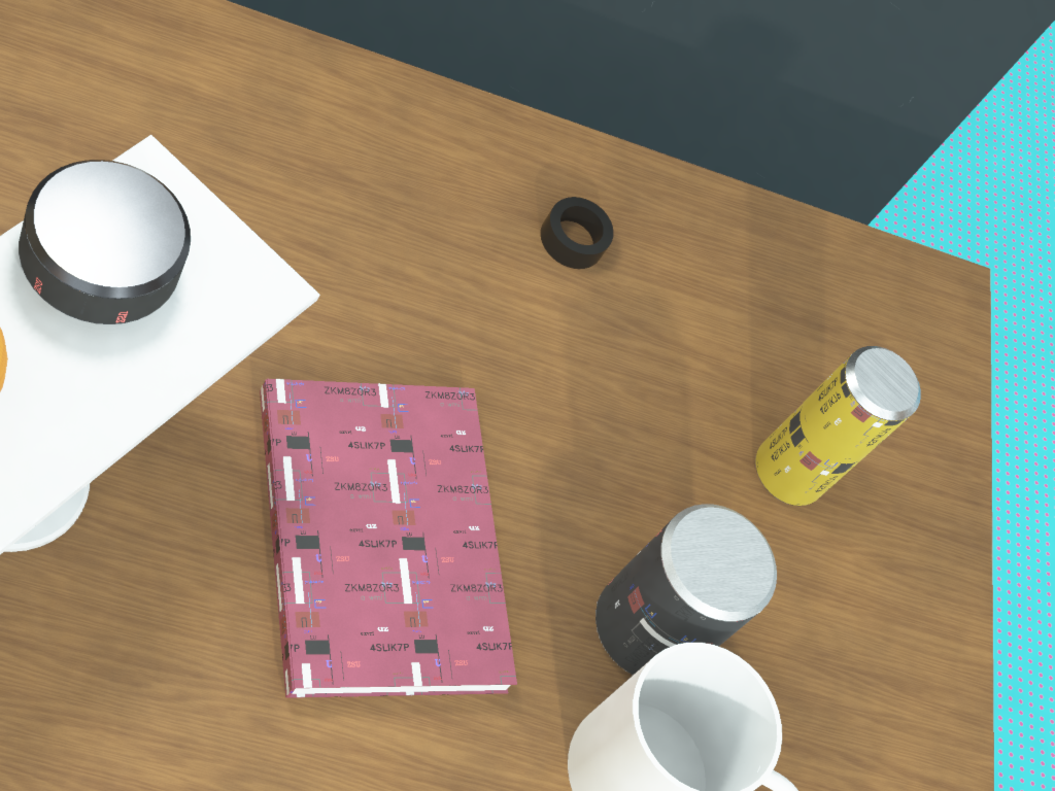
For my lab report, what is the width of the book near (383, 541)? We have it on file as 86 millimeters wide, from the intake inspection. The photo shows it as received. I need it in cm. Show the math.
True span ~ 8.6 cm, as given
There's nothing to calculate: the width is 8.6 cm.
